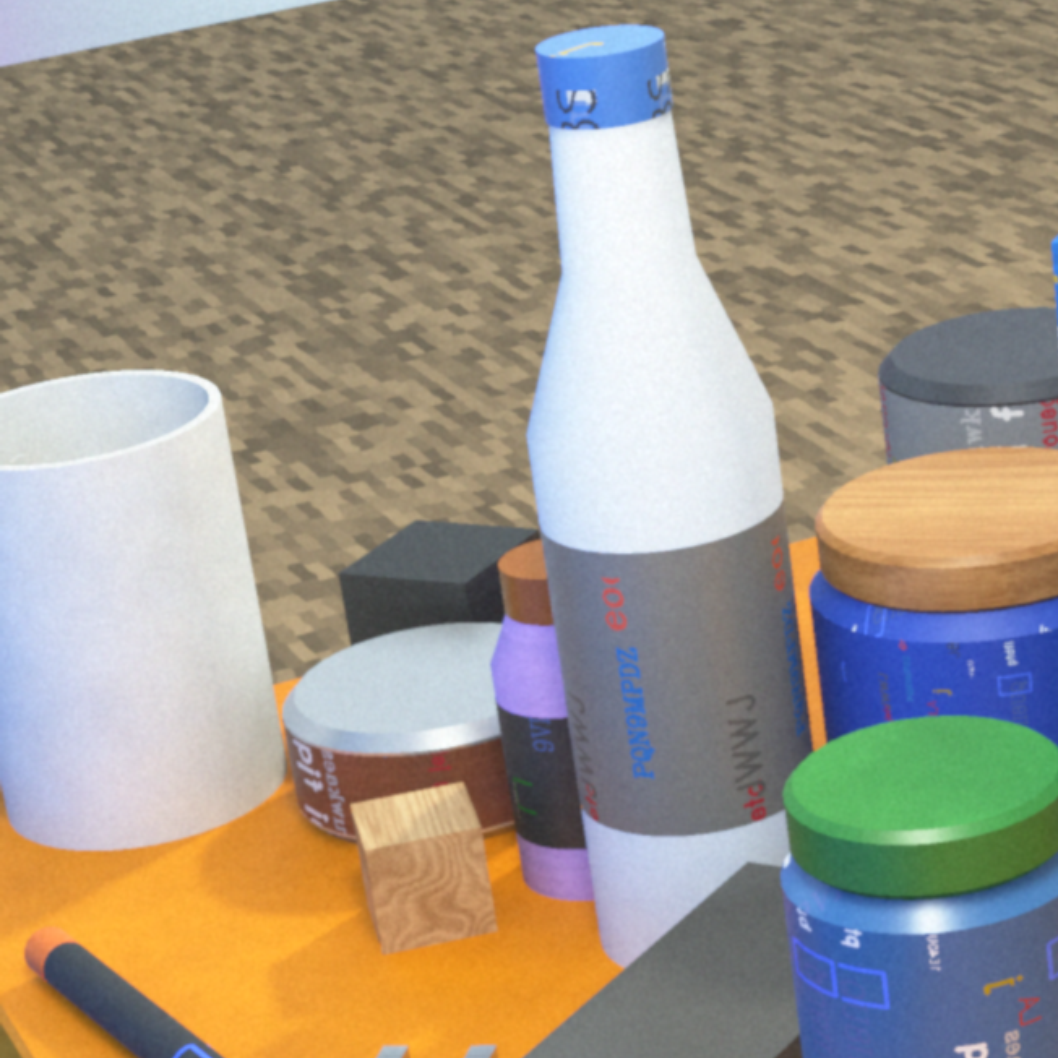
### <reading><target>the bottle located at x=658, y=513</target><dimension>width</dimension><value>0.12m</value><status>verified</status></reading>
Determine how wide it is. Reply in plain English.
The span of the bottle located at x=658, y=513 from edge to edge is 0.12m.

